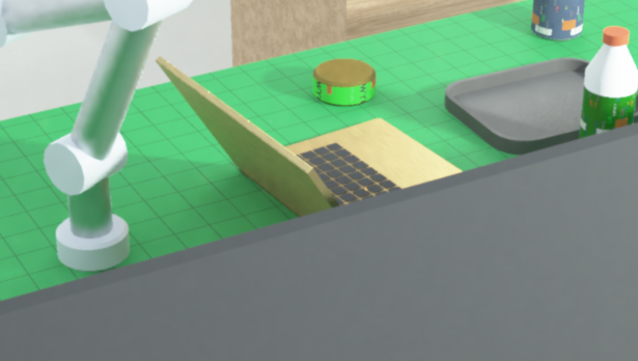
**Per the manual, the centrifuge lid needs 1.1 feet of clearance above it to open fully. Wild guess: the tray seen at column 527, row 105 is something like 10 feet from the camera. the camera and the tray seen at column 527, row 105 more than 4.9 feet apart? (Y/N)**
Y

